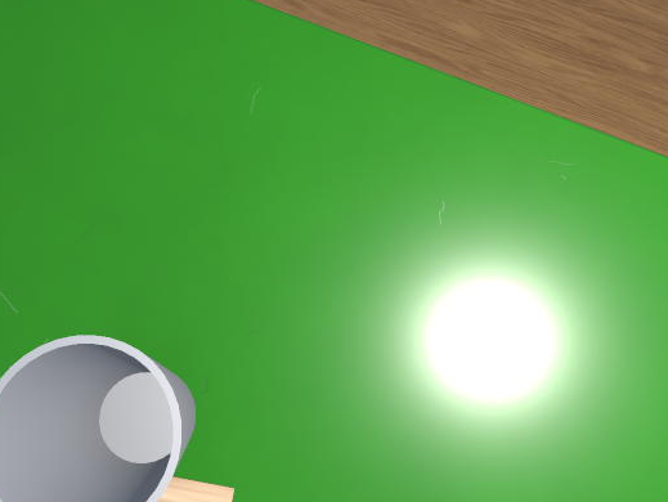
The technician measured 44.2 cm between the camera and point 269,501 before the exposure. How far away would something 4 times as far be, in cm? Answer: 176.8 cm
